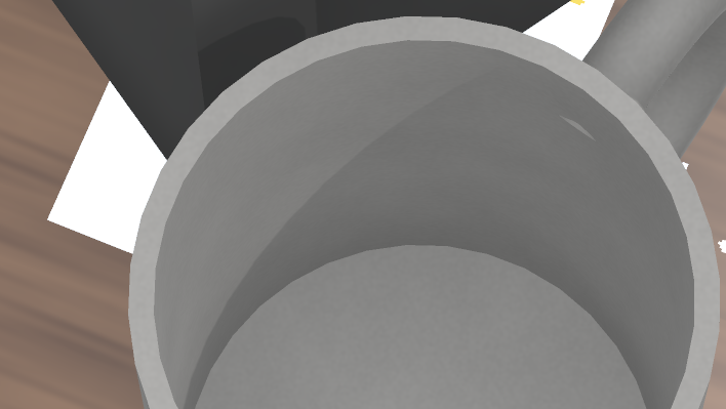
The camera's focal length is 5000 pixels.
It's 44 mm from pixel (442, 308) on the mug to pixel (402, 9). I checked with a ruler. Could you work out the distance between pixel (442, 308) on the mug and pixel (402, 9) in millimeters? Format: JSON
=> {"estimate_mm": 44}
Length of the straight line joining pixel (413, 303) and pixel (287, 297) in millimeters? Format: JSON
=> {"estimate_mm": 15}
